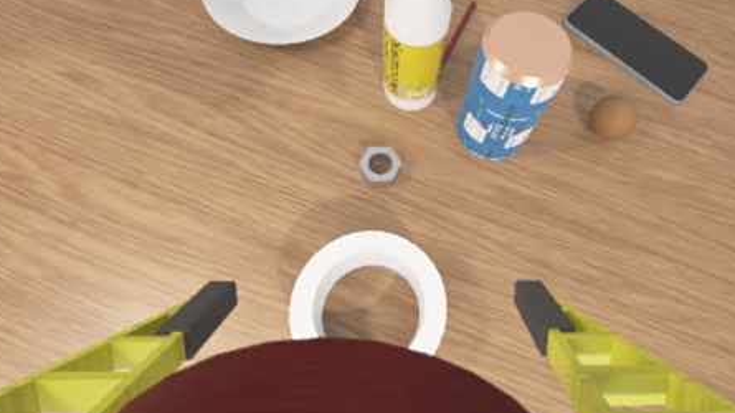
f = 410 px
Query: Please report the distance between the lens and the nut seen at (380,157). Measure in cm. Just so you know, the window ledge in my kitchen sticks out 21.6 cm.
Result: 36.9
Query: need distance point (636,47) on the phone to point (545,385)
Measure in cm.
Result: 35.4
